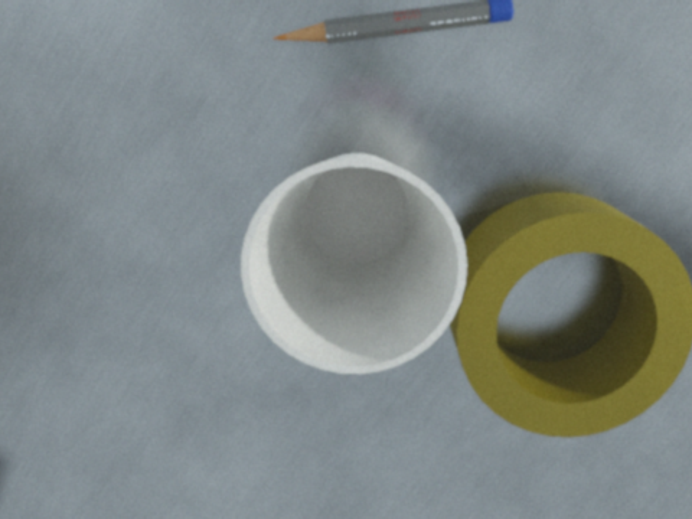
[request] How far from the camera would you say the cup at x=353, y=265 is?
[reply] 36.5 cm
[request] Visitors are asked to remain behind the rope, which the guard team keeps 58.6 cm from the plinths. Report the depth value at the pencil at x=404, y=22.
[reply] 33 cm
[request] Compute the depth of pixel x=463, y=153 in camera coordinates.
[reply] 35.6 cm
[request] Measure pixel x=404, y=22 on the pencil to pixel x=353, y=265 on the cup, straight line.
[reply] 12 cm
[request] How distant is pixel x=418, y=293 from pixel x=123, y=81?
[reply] 17.6 cm
